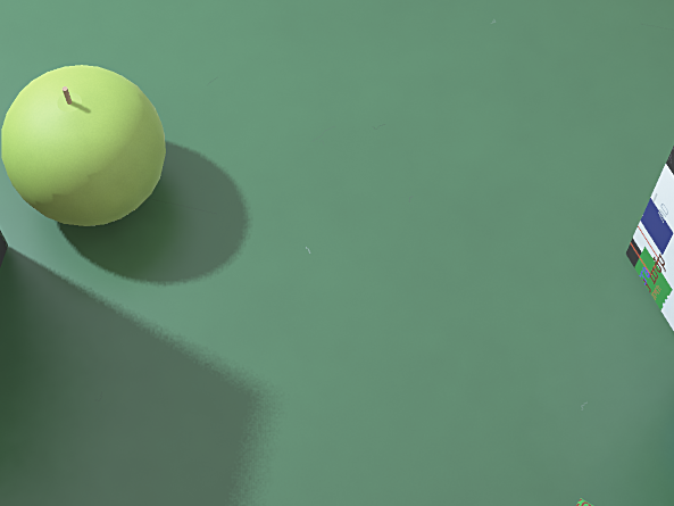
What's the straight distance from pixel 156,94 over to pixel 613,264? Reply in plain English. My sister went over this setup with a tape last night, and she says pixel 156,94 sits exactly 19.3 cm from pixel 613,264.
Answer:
It comes to 19.3 cm.
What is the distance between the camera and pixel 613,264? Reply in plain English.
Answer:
44.3 cm.
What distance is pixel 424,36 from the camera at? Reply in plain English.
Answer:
49.6 cm from the camera.
